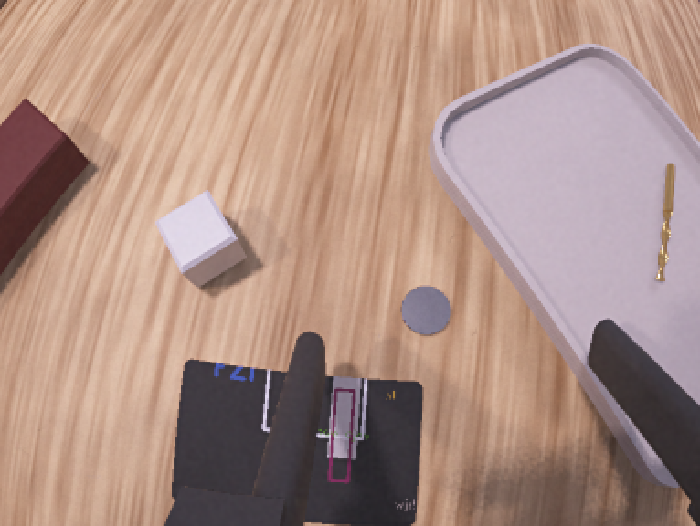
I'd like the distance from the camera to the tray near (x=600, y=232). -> 6.9 inches
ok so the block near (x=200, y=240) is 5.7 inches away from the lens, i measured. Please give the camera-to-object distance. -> 5.7 inches
